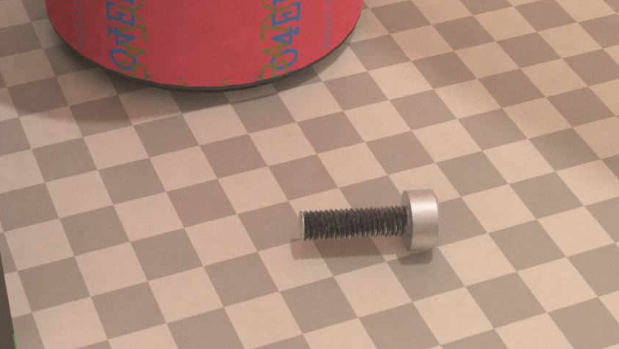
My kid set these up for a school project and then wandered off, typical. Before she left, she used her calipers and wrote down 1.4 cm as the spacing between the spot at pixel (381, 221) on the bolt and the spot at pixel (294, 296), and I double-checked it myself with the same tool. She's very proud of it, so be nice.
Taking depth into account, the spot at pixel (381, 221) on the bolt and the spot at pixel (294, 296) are 1.4 cm apart.
